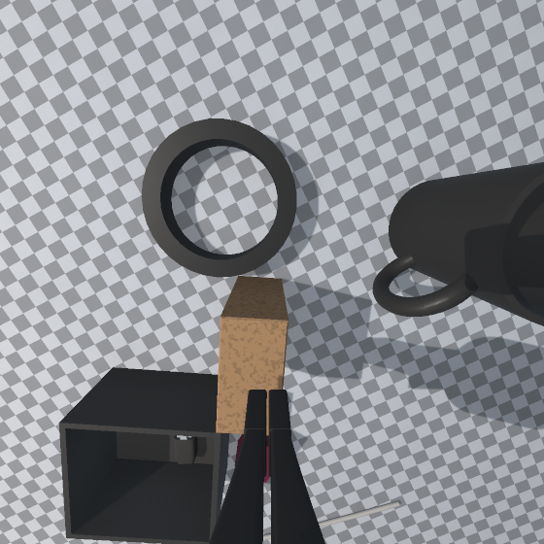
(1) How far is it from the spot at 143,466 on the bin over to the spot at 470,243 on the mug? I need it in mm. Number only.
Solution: 285
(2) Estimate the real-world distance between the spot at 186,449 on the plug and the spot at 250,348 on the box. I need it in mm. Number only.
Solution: 154
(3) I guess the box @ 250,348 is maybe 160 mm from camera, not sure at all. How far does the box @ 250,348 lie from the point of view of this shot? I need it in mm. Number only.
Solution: 153
